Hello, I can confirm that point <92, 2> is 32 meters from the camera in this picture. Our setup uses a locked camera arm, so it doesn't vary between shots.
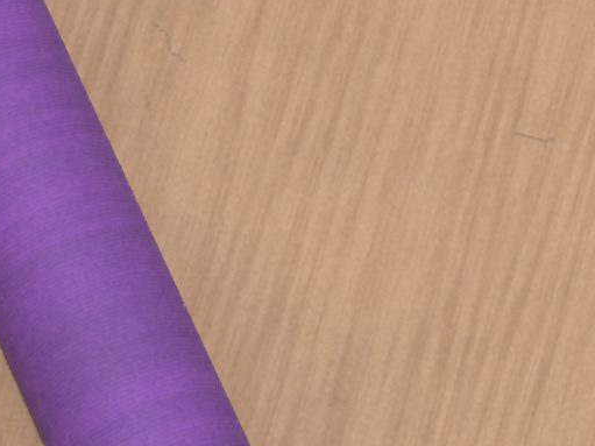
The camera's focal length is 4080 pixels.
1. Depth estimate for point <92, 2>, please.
It looks closer to 0.577 meters, so I'd double-check that 32 meters.
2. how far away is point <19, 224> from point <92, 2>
0.051 meters
